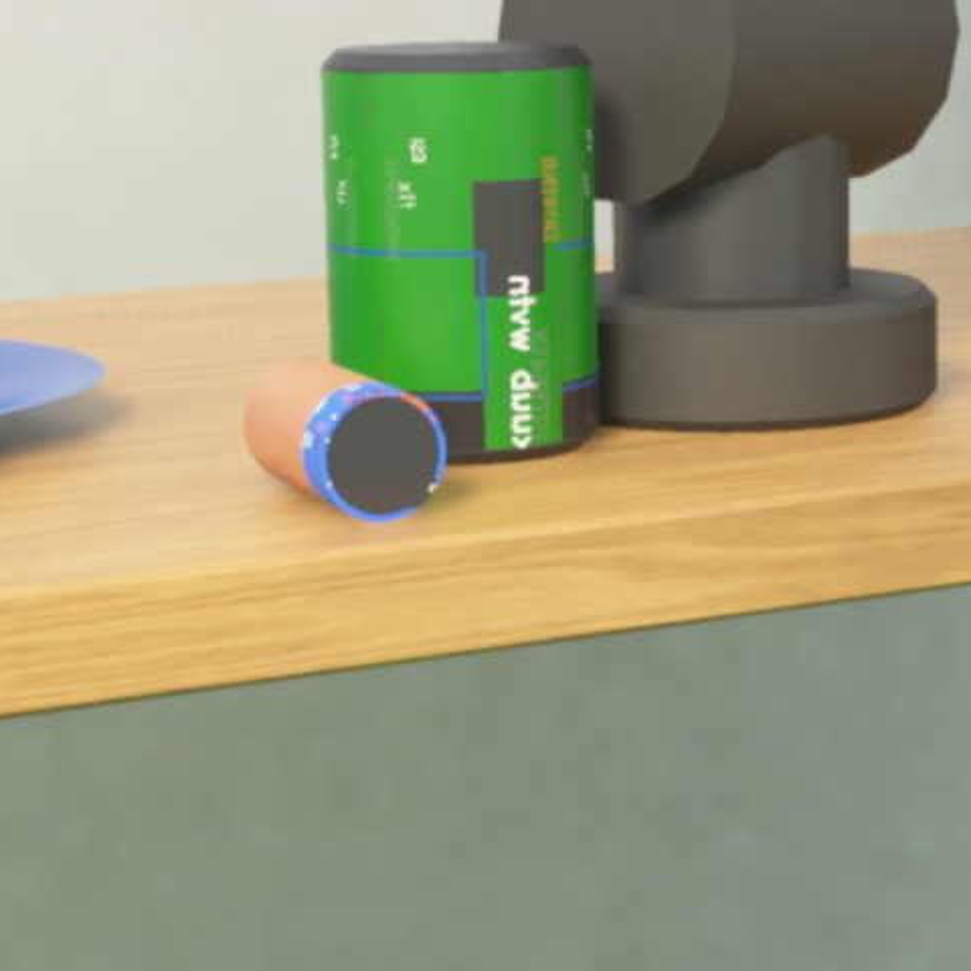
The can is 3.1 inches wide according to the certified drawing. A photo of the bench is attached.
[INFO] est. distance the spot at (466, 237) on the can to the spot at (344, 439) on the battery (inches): 3.9
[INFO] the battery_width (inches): 1.4
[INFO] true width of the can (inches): 3.1
